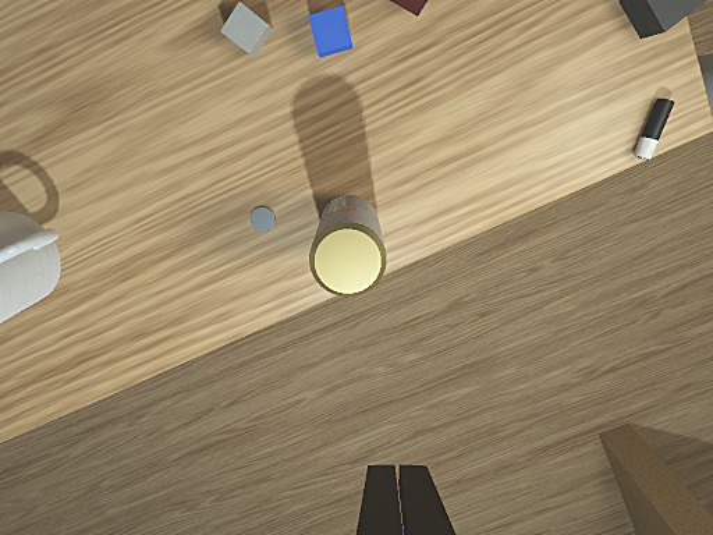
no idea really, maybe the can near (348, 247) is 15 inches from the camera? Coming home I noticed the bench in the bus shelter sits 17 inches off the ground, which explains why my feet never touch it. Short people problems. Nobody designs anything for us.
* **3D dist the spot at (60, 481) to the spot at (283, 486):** 26 inches.
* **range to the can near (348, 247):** 14 inches.
